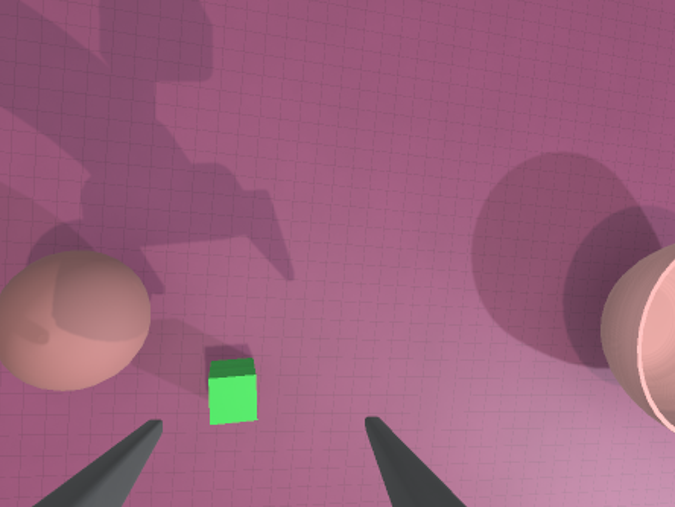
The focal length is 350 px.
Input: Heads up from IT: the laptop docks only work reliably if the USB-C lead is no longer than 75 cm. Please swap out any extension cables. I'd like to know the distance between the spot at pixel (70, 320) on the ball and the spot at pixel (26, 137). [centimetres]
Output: 11.9
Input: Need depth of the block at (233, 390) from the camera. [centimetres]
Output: 19
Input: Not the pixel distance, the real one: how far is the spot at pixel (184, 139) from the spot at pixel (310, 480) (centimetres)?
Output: 23.2
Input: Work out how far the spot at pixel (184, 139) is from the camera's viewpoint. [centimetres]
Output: 19.6
